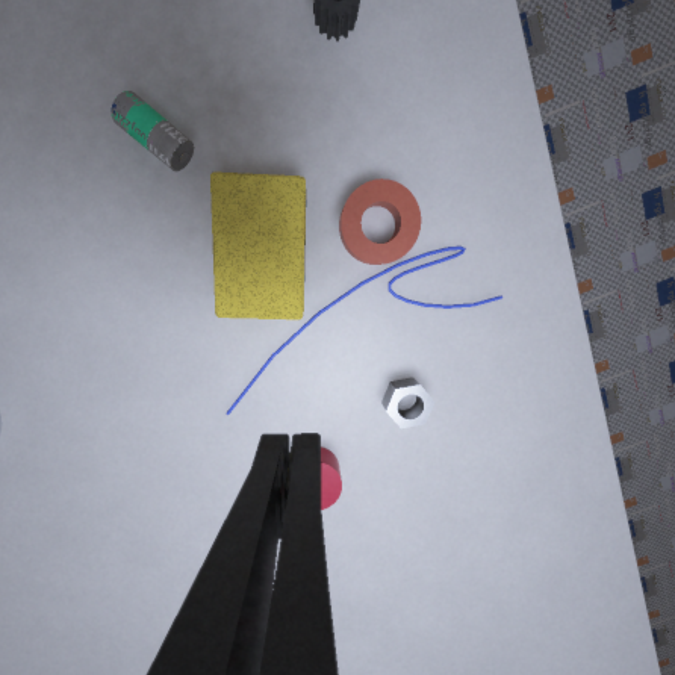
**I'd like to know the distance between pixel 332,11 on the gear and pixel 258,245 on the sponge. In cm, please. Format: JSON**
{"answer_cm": 16.6}

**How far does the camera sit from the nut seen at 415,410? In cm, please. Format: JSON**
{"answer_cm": 29.4}

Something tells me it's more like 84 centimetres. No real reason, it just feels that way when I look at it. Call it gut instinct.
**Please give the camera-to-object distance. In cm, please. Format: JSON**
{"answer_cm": 29.4}

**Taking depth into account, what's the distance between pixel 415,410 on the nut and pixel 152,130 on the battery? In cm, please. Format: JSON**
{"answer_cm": 30.6}

